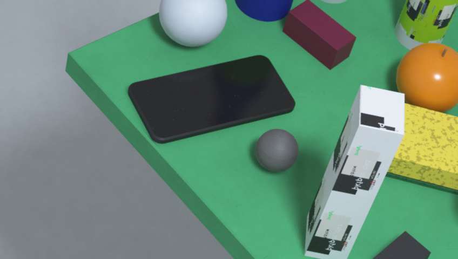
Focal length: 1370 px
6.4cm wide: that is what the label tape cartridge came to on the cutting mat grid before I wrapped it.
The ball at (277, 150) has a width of 3.9cm.
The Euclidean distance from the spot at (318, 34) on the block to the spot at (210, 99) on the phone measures 13.6cm.
